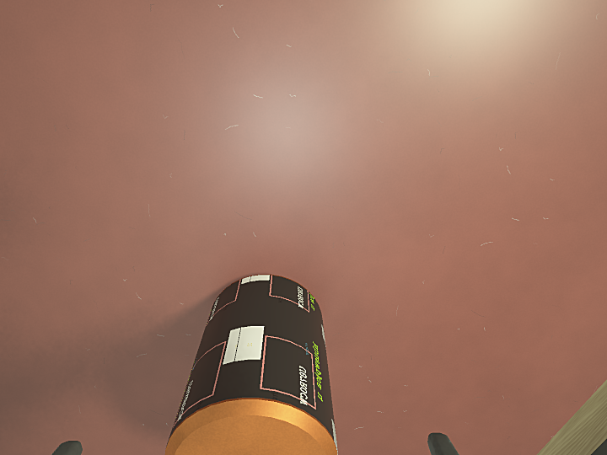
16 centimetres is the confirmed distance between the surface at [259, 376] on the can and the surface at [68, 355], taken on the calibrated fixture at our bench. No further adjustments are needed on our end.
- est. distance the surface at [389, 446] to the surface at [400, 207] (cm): 18
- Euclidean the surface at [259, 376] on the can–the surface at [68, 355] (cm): 16
